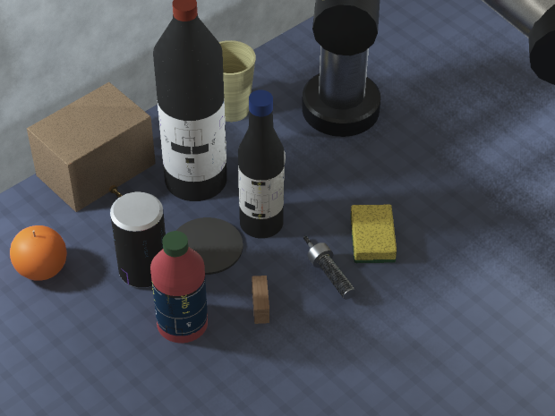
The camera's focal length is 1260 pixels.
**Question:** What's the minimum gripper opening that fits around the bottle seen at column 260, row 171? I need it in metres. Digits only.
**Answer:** 0.06

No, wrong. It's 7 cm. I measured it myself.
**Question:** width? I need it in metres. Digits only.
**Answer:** 0.07

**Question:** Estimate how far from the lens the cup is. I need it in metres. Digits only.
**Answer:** 2.11

